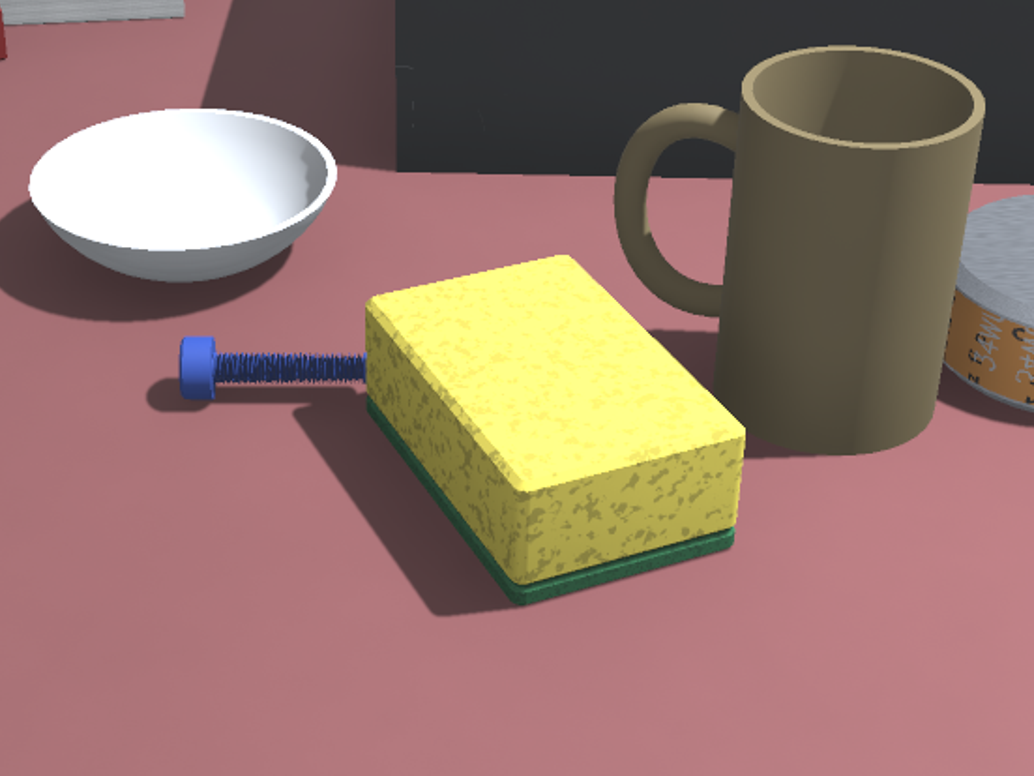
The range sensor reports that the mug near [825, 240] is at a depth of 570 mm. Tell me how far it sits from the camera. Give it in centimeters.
57 cm

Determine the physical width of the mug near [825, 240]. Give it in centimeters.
10.2 cm

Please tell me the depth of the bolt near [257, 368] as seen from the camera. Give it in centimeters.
62.6 cm

